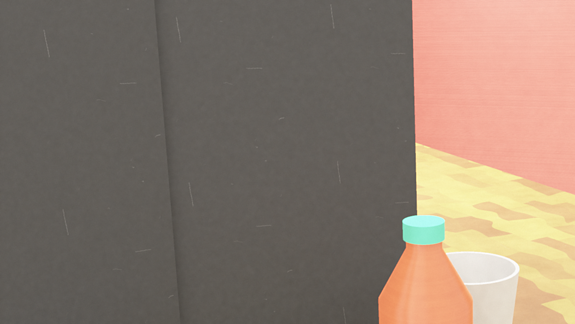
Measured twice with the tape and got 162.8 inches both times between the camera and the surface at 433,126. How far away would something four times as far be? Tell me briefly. That would be 651.2 inches.
